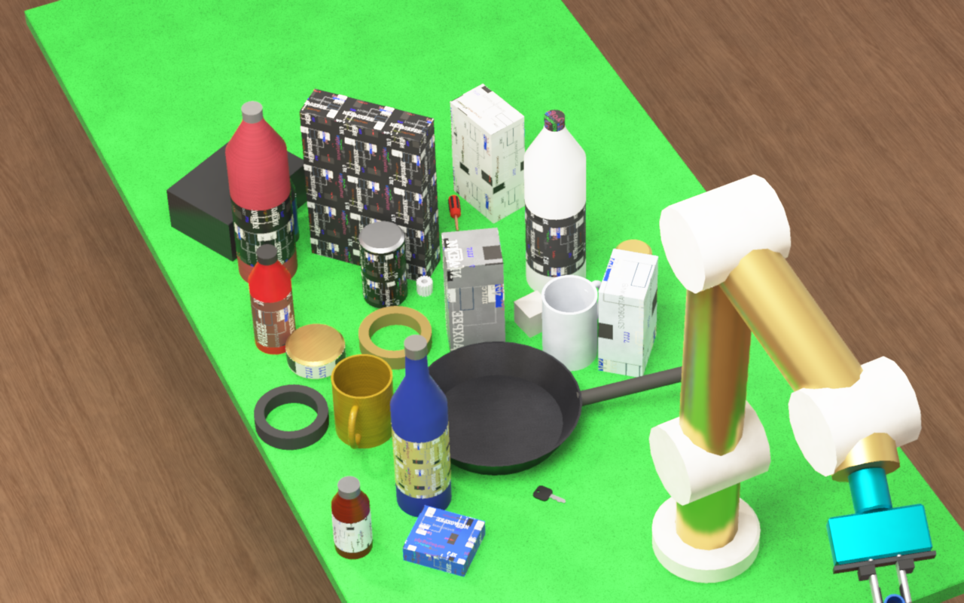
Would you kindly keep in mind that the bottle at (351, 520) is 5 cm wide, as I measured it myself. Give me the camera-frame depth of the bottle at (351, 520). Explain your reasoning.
Physical size = 5.0 cm, as given
Edge pixels: (332, 519), (371, 516)
Size in pixels = sqrt((371 - 332)**2 + (519 - 516)**2) = 39 px
Focal length ~ 2980 px
Depth = focal length * physical size / size in pixels = 2980 * 5.0 / 39 = 382.1 cm
